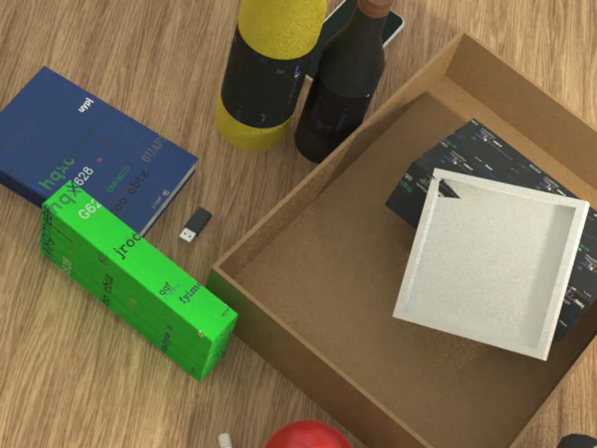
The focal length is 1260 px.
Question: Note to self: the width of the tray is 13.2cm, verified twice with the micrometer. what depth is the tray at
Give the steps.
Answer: Physical span = 13.2 cm, as given
Edges: (415, 239), (568, 281)
Span in the image = sqrt((568 - 415)^2 + (281 - 239)^2) = 159 px
Distance from the camera = focal length * physical span / span in the image = 1260 * 13.2 / 159 = 104.6 cm
